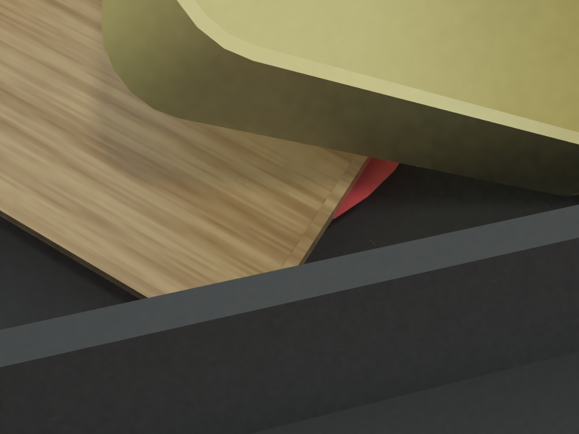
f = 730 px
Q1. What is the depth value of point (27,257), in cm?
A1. 39.4

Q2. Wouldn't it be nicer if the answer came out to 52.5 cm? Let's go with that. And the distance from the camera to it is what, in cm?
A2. 39.4

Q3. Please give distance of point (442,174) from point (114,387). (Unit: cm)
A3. 25.4

